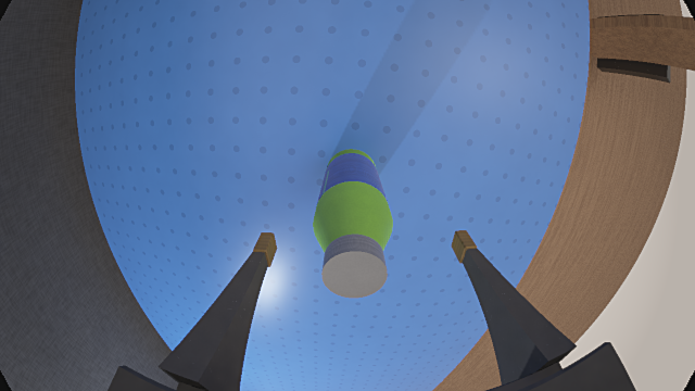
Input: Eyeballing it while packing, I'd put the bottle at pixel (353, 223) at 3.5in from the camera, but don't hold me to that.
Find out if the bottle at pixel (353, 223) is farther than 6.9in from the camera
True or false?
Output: false
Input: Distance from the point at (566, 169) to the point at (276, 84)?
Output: about 14.2in
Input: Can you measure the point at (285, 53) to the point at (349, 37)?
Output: about 2.3in
